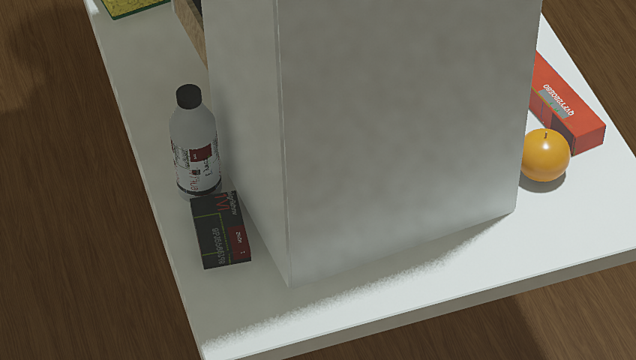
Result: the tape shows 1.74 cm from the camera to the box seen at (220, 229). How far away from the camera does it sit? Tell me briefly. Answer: It looks closer to 1.74 m, so I'd double-check that 1.74 cm.
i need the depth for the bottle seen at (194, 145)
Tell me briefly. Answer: It's roughly 1.72 m from the lens.
